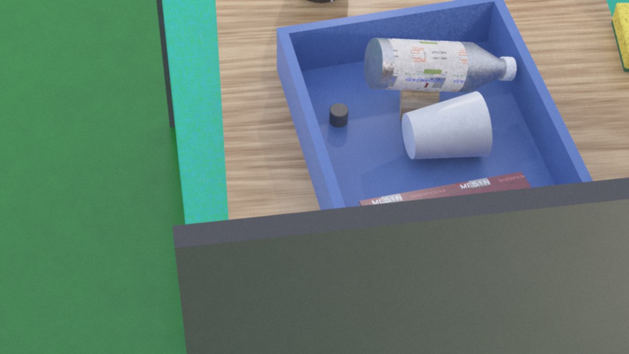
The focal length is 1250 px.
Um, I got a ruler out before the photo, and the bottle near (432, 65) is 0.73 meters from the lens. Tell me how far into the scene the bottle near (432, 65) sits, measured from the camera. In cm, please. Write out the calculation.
Depth = 73.0 cm, as given
Answer: 73.0 cm
